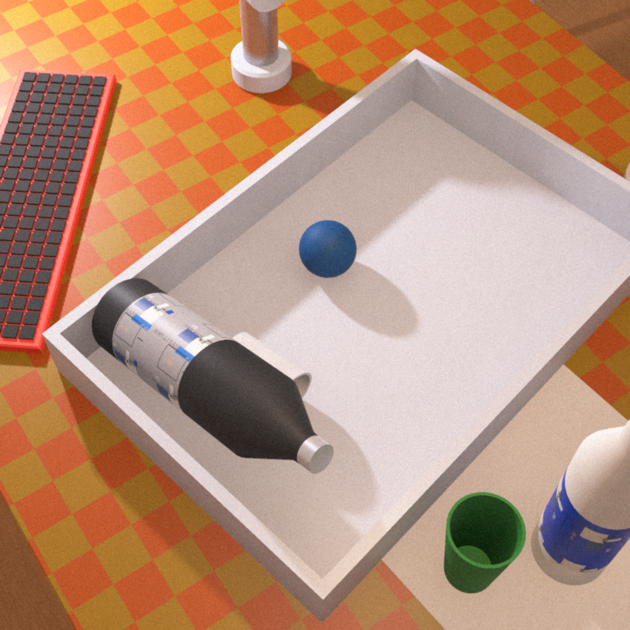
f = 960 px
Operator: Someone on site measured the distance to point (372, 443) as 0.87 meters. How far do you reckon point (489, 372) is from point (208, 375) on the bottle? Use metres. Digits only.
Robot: 0.288
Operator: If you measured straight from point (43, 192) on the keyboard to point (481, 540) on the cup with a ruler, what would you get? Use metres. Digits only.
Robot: 0.575
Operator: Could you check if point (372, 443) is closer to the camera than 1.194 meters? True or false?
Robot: true
